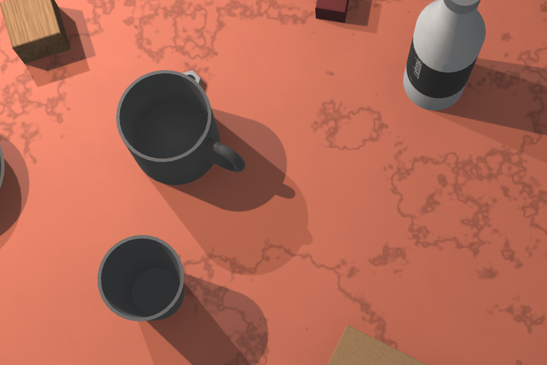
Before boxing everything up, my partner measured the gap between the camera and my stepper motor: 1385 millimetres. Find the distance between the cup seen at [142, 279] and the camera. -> roughly 1048 millimetres
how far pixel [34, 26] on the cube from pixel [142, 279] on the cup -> roughly 262 millimetres
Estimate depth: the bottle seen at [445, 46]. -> roughly 926 millimetres
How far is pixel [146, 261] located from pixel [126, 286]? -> roughly 29 millimetres
